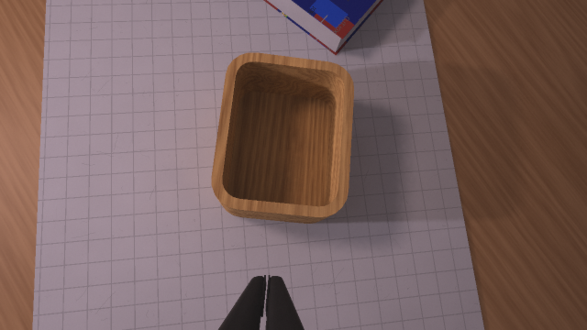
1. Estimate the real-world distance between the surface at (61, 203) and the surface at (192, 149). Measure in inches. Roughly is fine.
about 4 inches
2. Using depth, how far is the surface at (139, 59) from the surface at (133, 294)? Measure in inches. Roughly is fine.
about 7 inches
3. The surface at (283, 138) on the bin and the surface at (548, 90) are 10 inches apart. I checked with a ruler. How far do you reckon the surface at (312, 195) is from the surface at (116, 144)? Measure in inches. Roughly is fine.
about 6 inches
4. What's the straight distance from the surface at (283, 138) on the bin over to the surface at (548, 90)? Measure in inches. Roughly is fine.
10 inches
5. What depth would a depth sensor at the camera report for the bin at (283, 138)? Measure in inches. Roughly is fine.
about 13 inches
